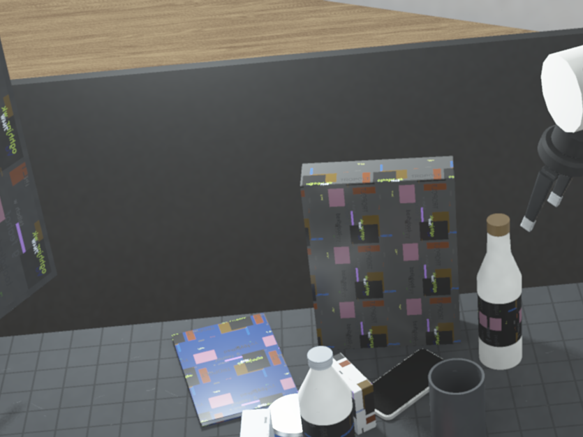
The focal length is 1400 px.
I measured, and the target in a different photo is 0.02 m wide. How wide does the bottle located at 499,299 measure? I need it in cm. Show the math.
Distance ≈ 188.2 cm
Opposite edges: (477, 291), (521, 291)
Span in the image = 521 - 477 = 44 px
Physical span = distance · span in the image / focal length = 188.2 · 44 / 1400 = 5.9 cm
